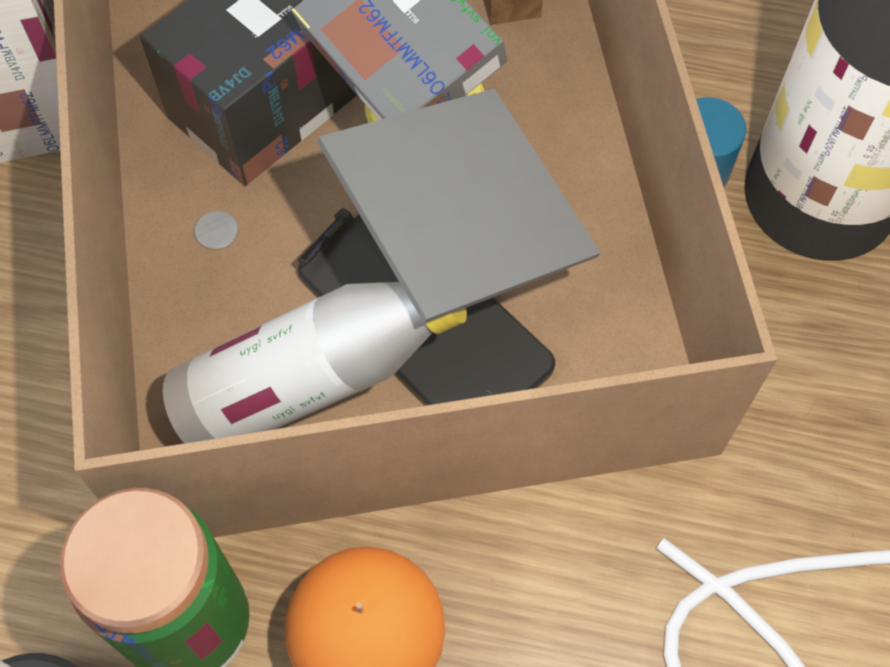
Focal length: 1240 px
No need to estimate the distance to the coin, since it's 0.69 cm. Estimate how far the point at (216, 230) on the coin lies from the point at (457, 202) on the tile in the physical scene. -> 0.17m
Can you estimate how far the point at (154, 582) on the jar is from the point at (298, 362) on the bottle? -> 0.13m
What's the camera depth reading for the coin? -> I think there's been a mix-up: it looks like 0.69m, not 0.69 cm.
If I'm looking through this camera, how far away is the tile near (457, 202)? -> 0.59m
